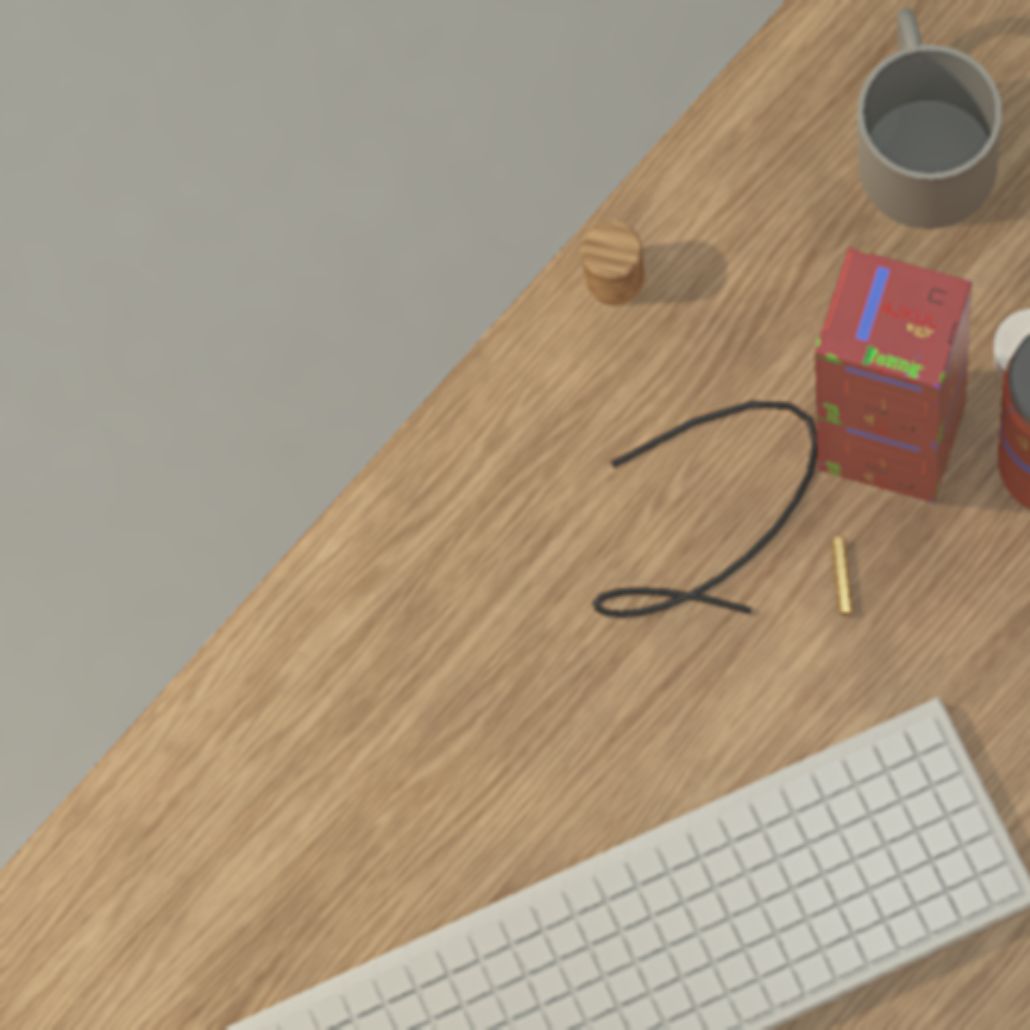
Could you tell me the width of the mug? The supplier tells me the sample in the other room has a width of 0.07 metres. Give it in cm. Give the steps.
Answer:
Distance ≈ 311.5 cm
Opposite edges: (859, 119), (998, 119)
Span in the image = 998 - 859 = 139 px
Focal length ≈ 5420 px
True span = distance × span in the image / focal length = 311.5 × 139 / 5420 = 8.0 cm
